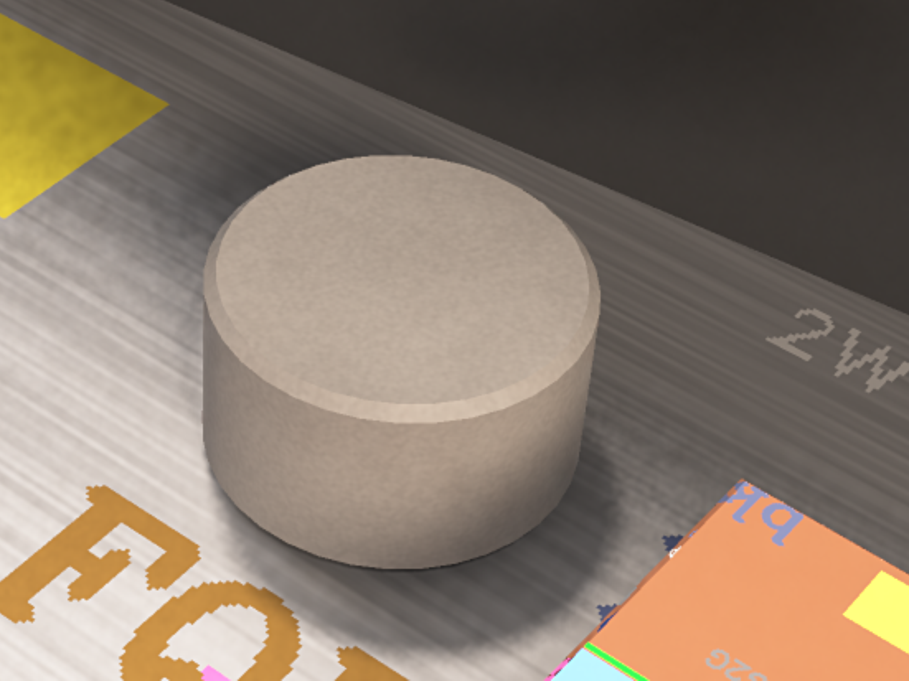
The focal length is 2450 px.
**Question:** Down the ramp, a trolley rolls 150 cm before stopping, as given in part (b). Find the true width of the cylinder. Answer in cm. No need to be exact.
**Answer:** 4 cm.

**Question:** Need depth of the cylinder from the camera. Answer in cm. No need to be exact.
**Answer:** 25 cm.

